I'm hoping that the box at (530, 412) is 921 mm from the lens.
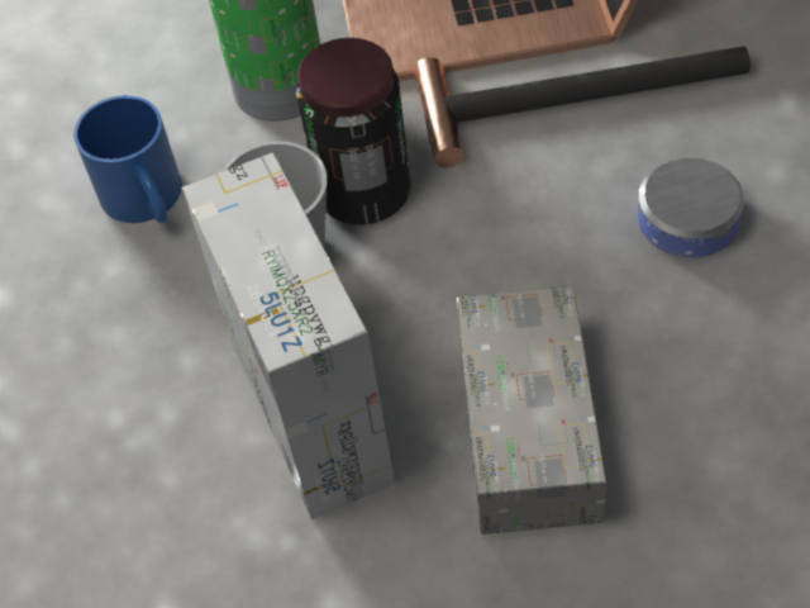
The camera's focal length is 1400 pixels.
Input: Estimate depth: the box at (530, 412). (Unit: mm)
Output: 1006
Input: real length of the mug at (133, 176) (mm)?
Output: 110
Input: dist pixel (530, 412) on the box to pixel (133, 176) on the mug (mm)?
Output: 403
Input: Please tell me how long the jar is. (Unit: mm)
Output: 161
